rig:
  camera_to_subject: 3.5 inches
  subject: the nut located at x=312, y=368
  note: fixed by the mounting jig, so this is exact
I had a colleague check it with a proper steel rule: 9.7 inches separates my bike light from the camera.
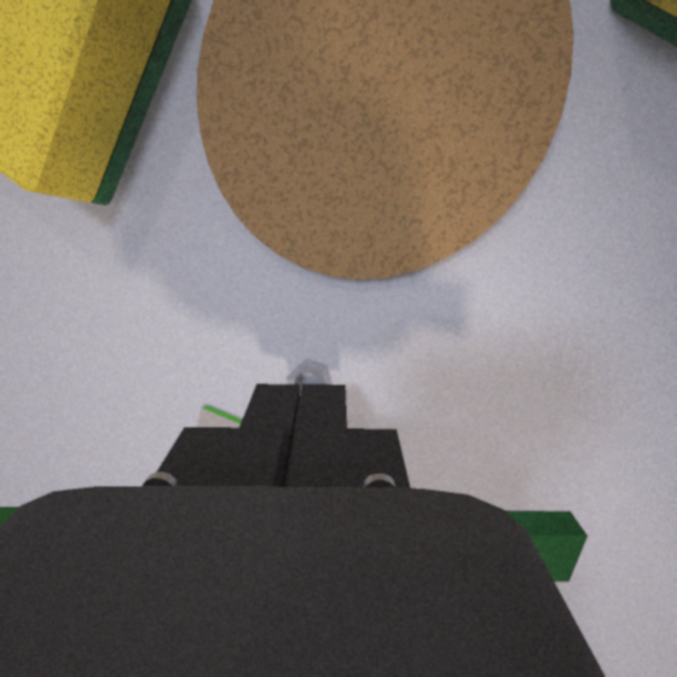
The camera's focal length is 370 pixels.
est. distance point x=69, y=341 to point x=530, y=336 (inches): 5
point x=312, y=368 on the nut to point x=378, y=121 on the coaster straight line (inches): 2.2
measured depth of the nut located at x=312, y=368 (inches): 3.5
